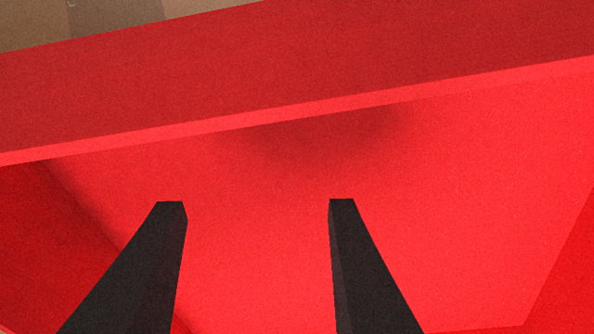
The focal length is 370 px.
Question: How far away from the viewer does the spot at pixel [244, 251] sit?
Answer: It's roughly 24.2 centimetres from the lens.

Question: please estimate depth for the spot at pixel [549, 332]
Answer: 27.5 centimetres or so.

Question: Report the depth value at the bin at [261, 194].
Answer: I'd say 20.5 centimetres.

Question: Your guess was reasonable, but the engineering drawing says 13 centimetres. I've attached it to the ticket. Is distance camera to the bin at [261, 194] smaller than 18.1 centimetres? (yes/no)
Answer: yes

